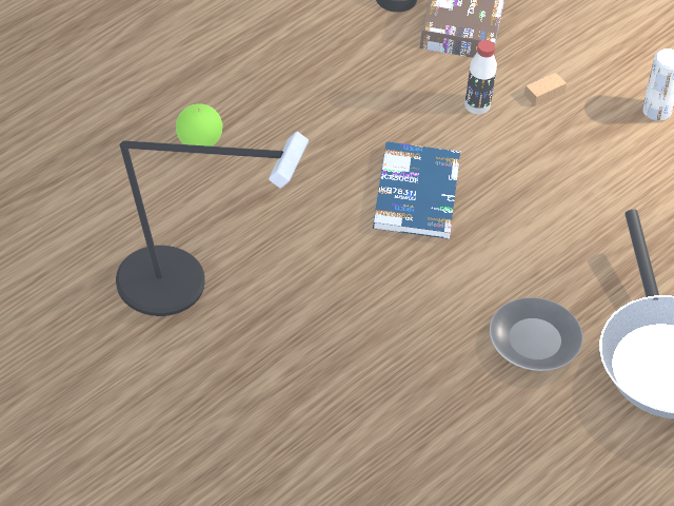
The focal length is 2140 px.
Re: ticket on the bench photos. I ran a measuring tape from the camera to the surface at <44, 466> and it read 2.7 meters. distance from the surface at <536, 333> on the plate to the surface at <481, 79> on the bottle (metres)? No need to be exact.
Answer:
0.4
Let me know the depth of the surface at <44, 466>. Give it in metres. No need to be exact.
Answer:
2.7
